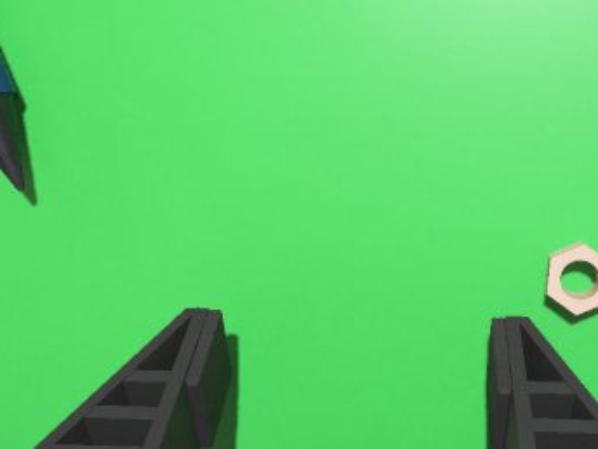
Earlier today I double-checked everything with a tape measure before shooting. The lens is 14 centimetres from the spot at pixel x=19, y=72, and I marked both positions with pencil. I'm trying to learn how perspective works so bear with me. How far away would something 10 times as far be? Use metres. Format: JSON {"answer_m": 1.4}
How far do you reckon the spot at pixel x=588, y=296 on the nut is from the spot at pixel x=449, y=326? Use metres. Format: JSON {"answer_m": 0.022}
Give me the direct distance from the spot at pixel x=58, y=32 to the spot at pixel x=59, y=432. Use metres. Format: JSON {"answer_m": 0.067}
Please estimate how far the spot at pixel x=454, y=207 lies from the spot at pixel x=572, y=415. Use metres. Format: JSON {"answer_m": 0.036}
